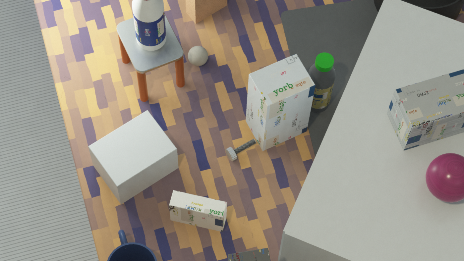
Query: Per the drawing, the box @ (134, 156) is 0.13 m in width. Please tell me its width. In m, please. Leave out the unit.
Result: 0.13
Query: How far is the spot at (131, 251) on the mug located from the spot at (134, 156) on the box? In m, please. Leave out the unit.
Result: 0.16
